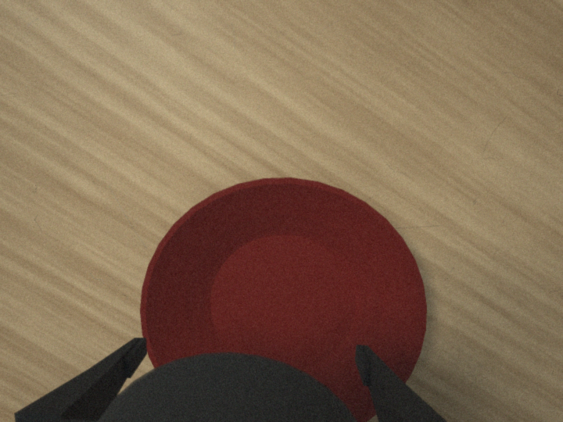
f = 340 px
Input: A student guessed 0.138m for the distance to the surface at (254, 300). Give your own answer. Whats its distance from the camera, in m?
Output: 0.193m
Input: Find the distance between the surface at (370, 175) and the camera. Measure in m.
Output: 0.184m
